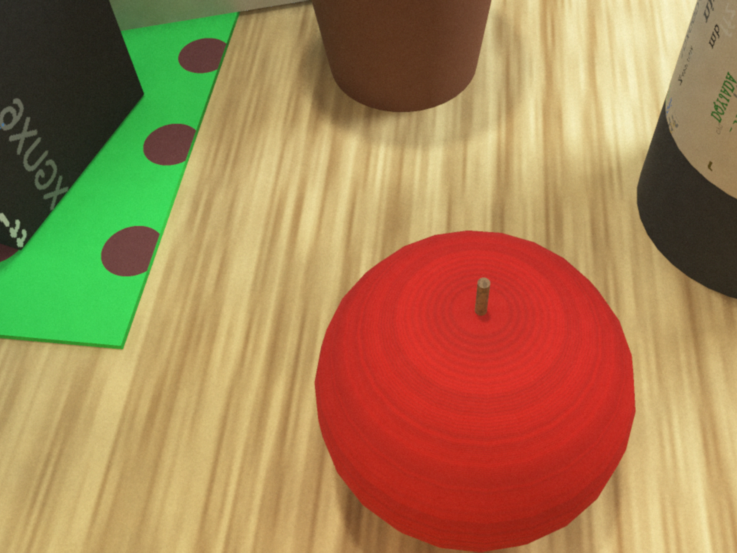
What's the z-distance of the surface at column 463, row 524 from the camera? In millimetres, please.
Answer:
169mm
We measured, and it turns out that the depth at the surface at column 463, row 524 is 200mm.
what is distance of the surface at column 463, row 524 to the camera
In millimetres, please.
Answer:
200mm
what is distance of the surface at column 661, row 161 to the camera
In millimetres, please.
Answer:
287mm
